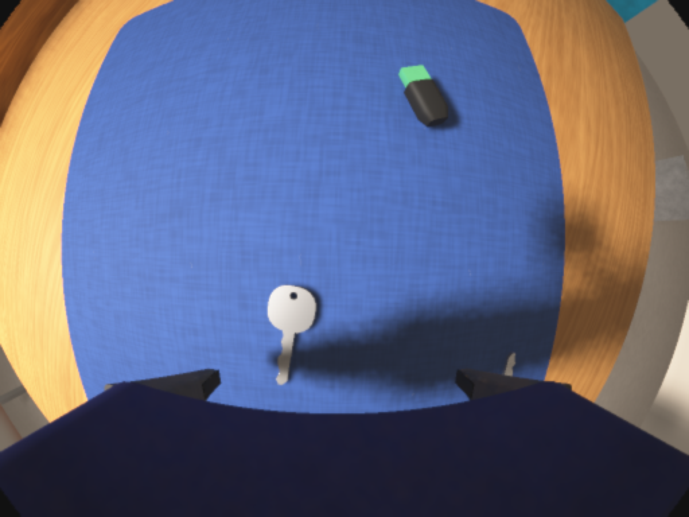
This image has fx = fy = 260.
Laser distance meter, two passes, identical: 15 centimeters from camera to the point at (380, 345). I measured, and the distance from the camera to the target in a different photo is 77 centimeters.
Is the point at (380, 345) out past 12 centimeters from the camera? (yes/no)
Yes
